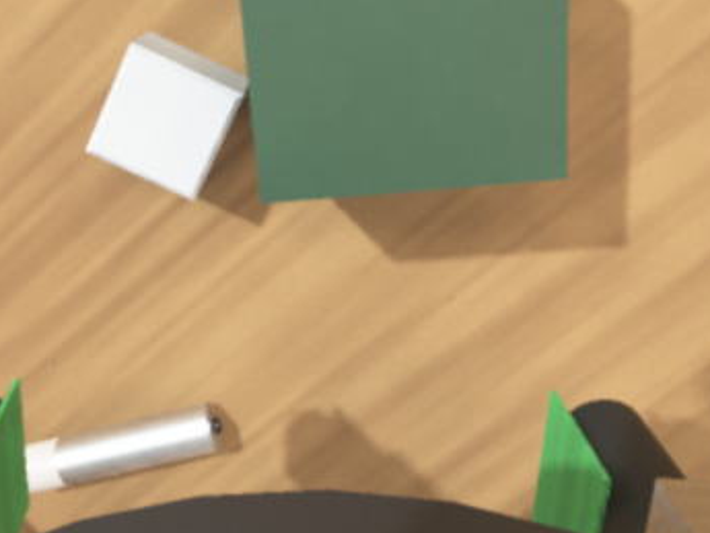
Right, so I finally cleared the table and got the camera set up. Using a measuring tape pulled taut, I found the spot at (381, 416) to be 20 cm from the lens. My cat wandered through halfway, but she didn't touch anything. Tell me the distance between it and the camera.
20 cm
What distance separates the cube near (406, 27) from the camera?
about 12.5 cm
